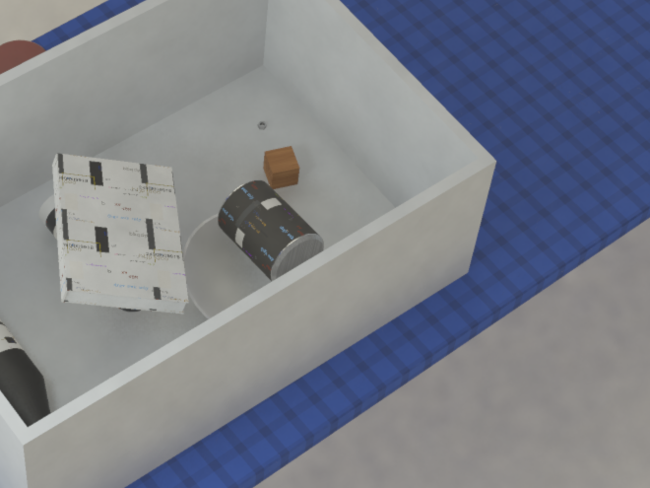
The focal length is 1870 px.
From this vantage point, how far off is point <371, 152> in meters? 2.23
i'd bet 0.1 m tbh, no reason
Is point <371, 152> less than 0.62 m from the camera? No.
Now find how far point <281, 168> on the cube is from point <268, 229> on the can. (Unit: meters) 0.17
